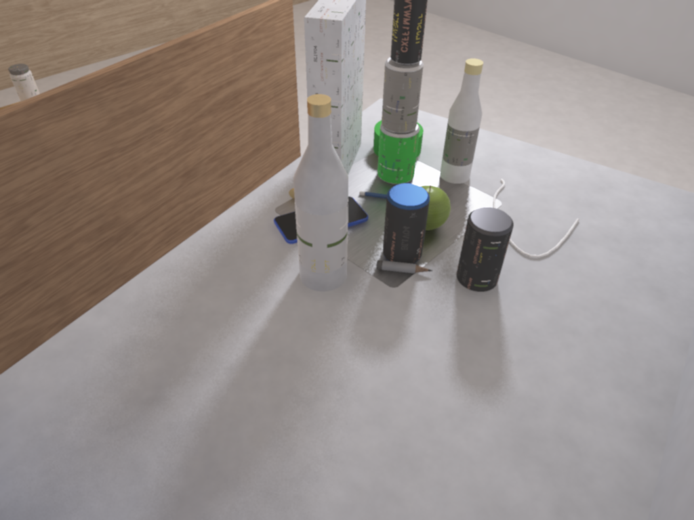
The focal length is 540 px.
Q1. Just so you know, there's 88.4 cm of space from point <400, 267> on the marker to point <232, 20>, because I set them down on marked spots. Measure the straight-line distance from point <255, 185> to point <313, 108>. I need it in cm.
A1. 106.1 cm

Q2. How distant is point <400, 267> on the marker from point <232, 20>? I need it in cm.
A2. 88.4 cm

